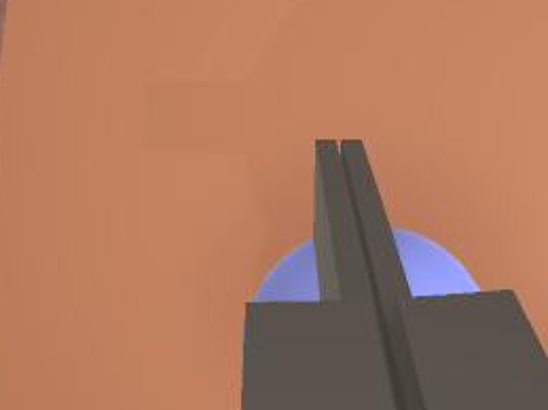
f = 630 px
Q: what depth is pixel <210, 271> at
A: Looks like 0.201m.
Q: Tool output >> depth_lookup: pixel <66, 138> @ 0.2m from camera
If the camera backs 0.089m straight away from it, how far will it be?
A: Going by the figure you gave, it's 0.289m.
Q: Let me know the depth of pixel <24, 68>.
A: Depth: 0.198m.
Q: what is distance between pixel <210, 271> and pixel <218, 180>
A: Straight line: 0.03m.
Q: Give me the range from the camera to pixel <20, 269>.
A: Depth: 0.209m.
